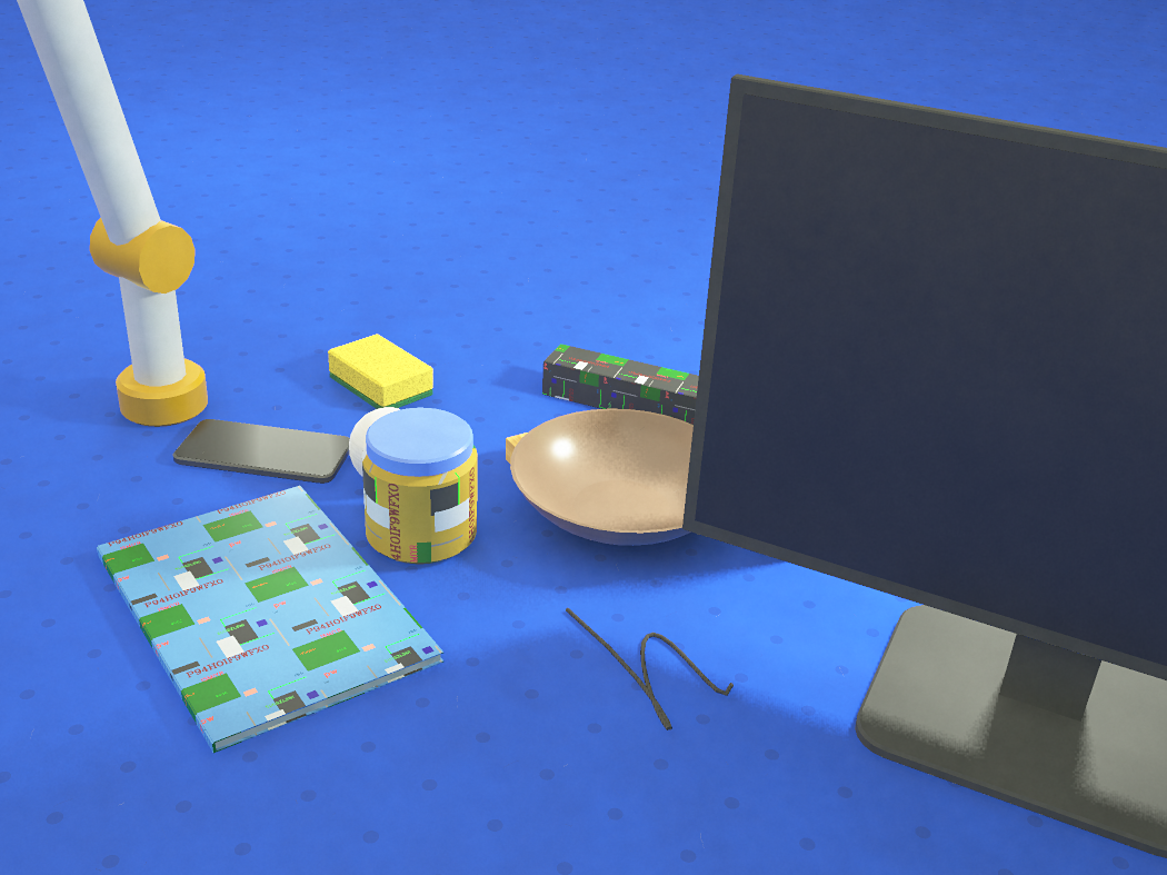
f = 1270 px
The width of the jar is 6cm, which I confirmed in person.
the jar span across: 6cm
